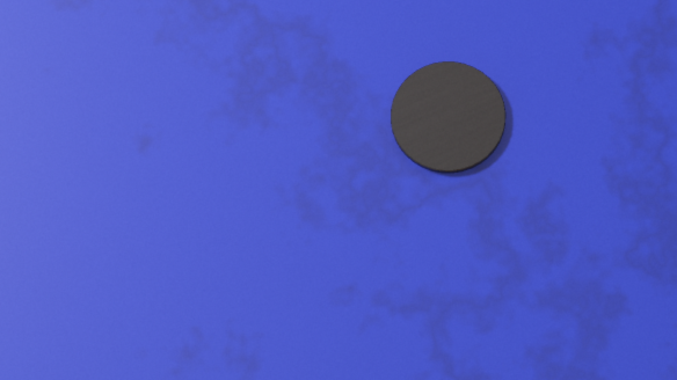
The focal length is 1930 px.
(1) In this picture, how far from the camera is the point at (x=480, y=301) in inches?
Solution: 16.4 inches
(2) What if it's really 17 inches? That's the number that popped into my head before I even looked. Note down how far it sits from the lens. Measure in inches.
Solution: 16.4 inches
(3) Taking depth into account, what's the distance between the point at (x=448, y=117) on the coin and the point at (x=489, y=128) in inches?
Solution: 0.4 inches
